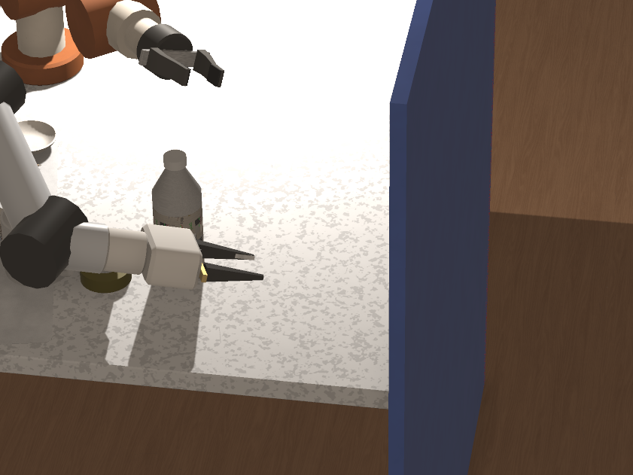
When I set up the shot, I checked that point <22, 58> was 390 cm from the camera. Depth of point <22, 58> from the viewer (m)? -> 3.9 metres
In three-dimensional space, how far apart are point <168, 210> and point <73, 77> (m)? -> 0.51 metres
